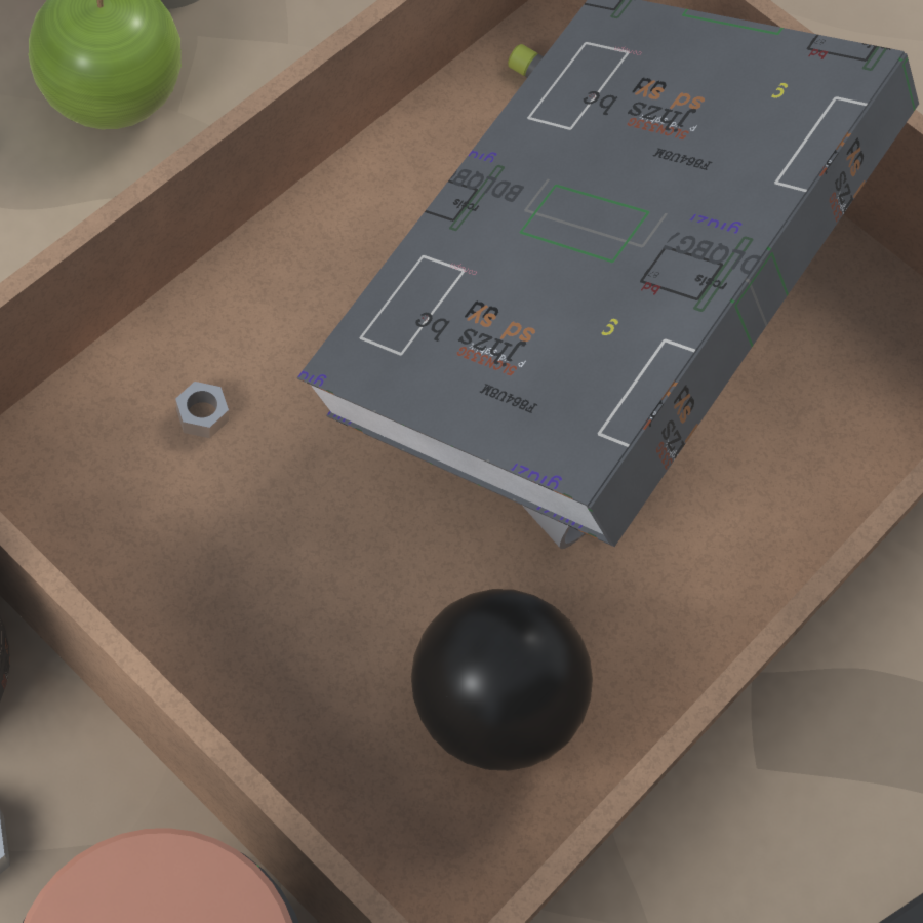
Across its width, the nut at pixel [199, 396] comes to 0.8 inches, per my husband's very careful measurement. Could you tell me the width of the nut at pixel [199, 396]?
0.8 inches
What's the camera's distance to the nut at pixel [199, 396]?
28.3 inches
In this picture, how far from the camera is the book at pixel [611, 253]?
24.5 inches
